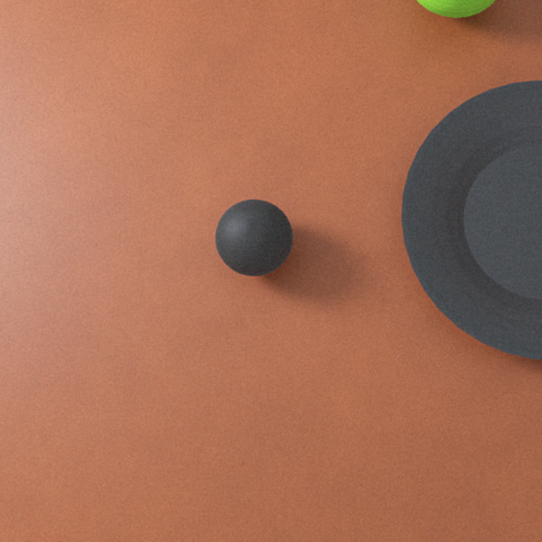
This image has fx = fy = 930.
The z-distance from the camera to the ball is 49.6 centimetres.
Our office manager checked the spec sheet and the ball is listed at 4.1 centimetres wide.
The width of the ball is 4.1 centimetres.
